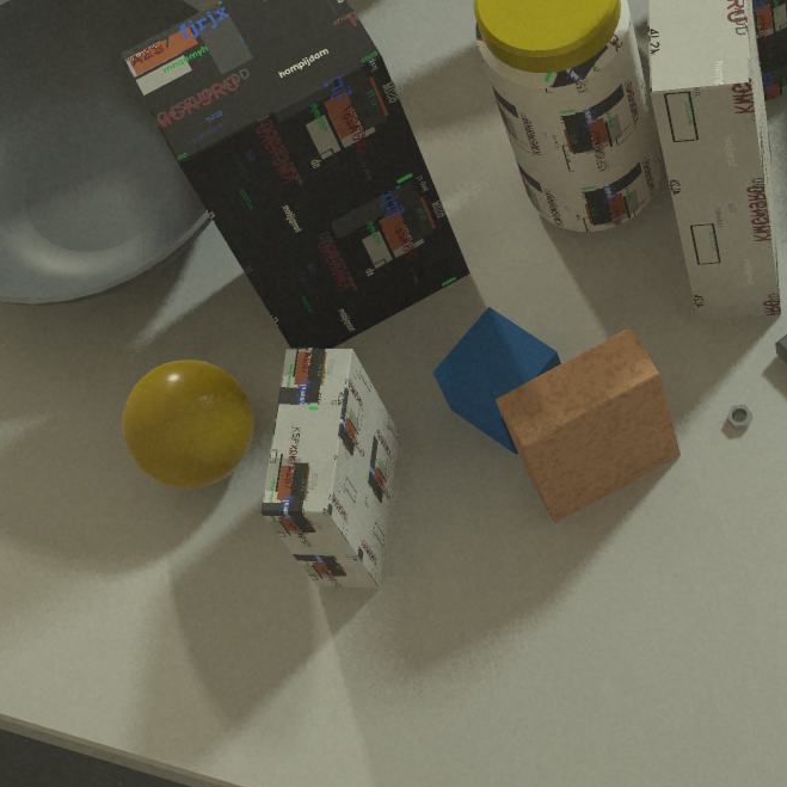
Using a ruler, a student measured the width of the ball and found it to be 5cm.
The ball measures 5cm across.
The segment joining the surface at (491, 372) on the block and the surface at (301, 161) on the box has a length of 11cm.
